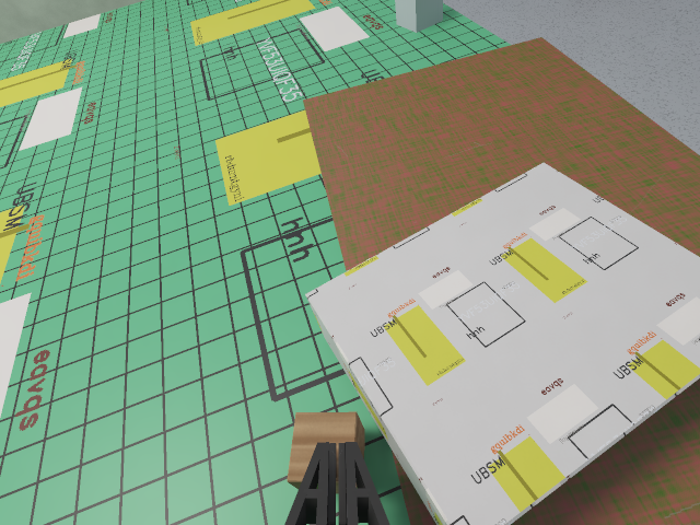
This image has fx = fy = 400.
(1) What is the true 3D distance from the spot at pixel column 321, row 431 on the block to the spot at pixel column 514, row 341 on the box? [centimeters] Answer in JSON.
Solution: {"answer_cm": 7.9}
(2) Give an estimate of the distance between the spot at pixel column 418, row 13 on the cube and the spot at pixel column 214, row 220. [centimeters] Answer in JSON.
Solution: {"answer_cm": 29.8}
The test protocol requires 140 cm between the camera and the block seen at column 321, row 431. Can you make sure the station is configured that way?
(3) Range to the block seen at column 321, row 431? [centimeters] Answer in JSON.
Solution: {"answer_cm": 15.2}
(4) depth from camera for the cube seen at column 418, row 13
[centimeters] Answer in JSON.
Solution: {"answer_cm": 39.7}
